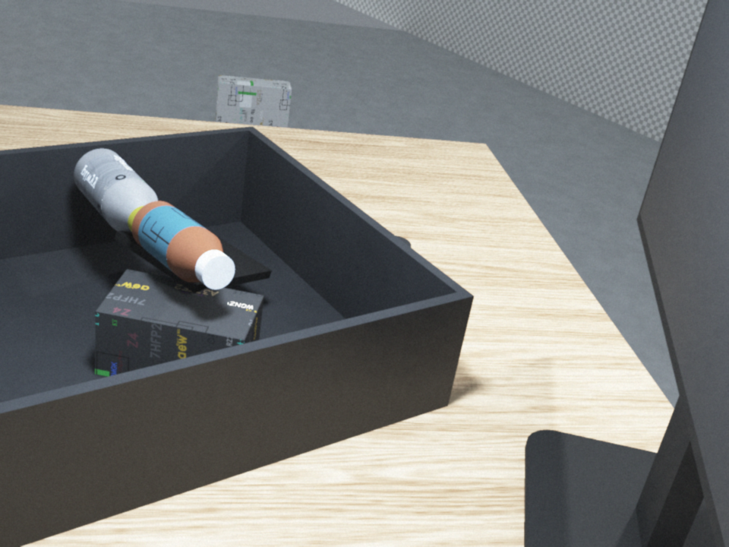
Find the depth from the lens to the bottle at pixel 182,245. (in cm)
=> 77.6
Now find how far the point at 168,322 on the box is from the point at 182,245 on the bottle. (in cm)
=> 6.7
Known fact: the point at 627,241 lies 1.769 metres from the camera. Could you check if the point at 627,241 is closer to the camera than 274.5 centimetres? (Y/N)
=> Y
